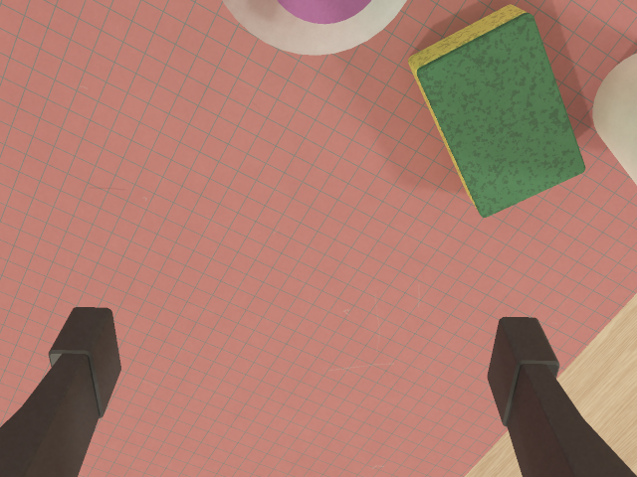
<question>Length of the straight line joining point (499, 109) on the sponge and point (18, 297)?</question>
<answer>31.4 cm</answer>
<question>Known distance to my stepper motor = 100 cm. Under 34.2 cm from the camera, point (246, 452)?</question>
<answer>no</answer>
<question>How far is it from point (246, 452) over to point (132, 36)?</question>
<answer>30.9 cm</answer>
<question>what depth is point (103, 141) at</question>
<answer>36.4 cm</answer>
